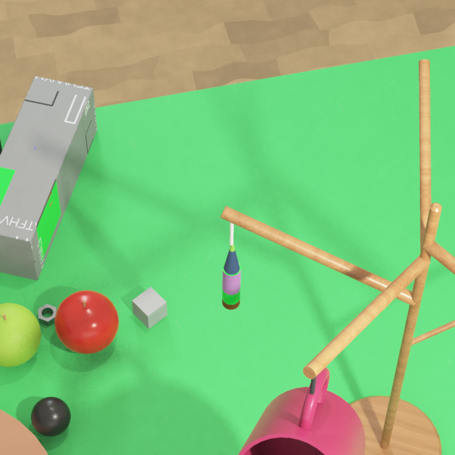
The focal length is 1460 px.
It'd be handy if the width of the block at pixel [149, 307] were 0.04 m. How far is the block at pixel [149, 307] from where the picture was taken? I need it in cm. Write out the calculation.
Physical span ≈ 3.4 cm
Edge pixels: (136, 317), (162, 298)
Span in the image = sqrt((162 - 136)^2 + (317 - 298)^2) = 32 px
Distance = focal length * physical span / span in the image = 1460 * 3.4 / 32 = 155.1 cm
